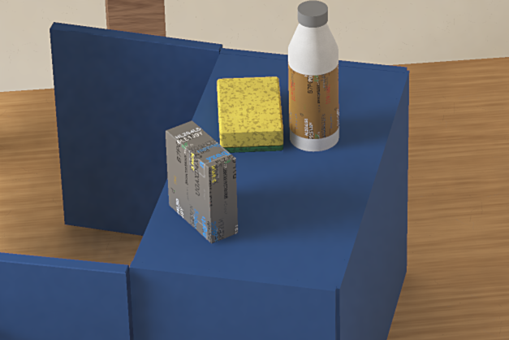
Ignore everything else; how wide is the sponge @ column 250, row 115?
6 cm
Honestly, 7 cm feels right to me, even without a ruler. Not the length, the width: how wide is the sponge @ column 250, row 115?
6 cm
